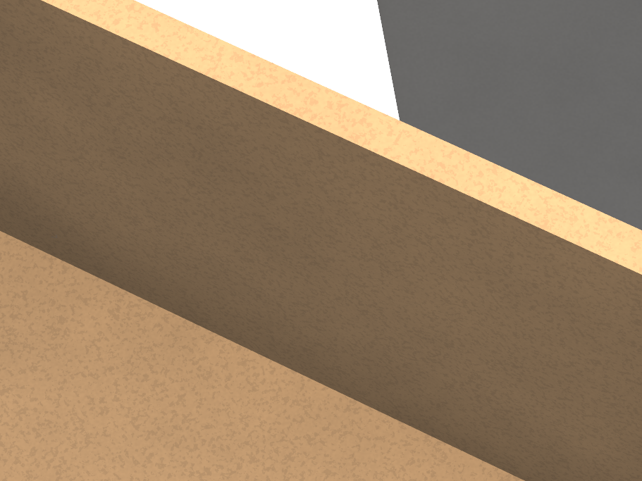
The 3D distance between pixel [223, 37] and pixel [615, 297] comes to 17.9 centimetres.
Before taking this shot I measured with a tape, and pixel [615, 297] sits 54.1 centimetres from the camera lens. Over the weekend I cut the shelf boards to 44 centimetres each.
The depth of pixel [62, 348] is 64.9 centimetres.
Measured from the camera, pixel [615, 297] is 54.1 centimetres away.
